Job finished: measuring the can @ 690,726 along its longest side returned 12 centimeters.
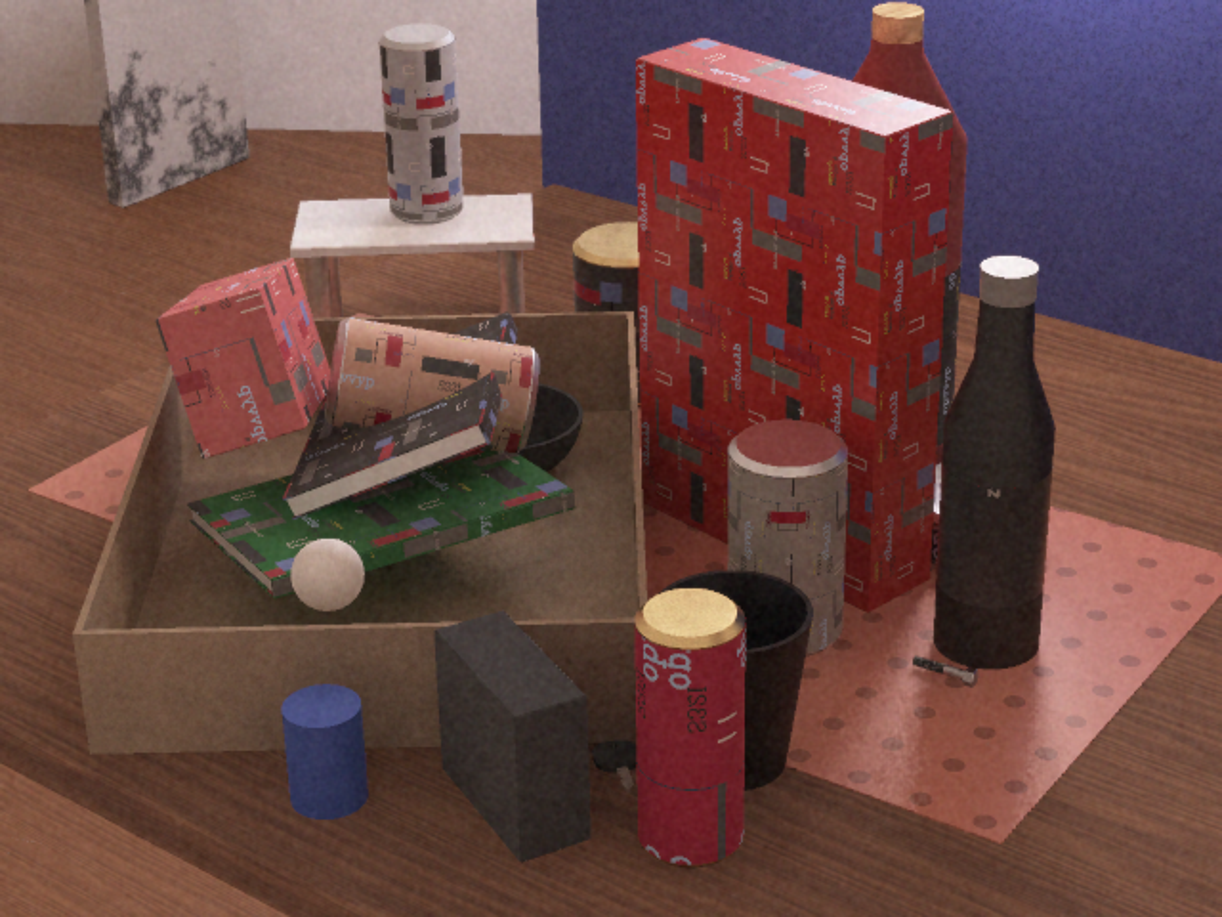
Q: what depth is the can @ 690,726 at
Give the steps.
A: True size ≈ 12.0 cm (from the question)
Opposite edges: (689, 589), (689, 866)
Size in the image = 866 − 589 = 277 px
Focal length ≈ 2390 px
Depth = focal length × true size / size in the image = 2390 × 12.0 / 277 = 103.5 cm
